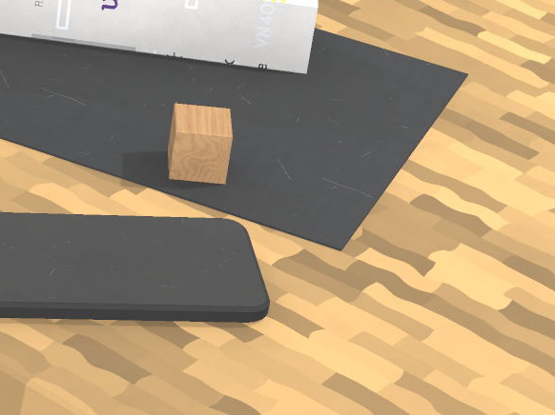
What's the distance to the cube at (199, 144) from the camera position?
112.2 centimeters
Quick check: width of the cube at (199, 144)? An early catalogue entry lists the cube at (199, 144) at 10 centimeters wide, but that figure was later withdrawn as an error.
2.9 centimeters
